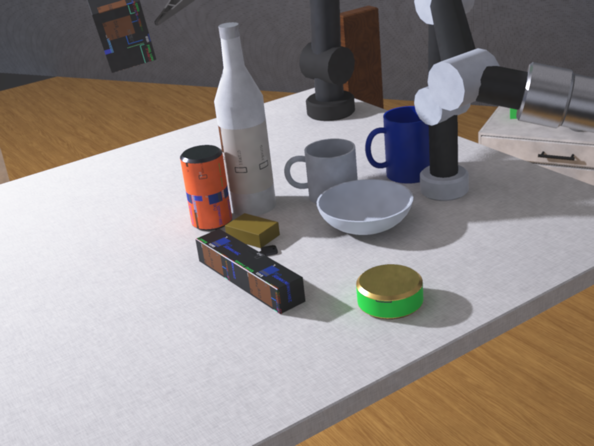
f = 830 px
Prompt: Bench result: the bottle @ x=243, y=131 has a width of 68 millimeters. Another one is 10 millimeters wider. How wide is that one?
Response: 78 millimeters

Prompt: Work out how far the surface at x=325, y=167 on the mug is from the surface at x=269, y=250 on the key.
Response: 163 millimeters

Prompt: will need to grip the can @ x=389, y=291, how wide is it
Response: 75 millimeters

